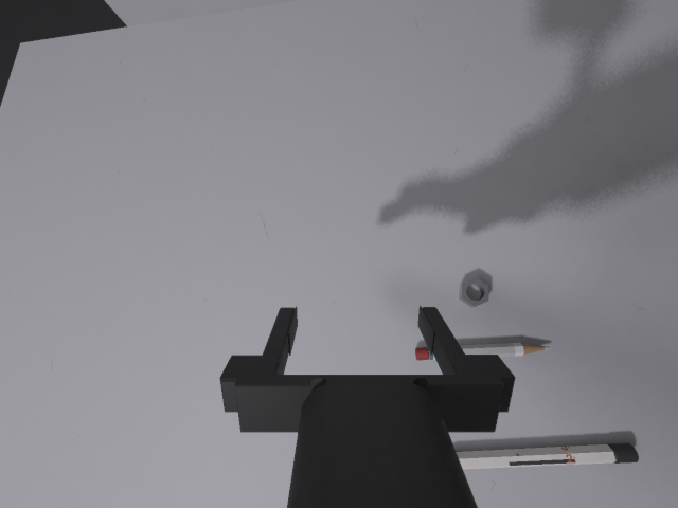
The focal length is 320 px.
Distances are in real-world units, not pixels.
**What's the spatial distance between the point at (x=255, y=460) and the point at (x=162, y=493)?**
Around 3.3 in, point to point.

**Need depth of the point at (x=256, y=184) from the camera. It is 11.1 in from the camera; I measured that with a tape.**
That's given as 11.1 in.

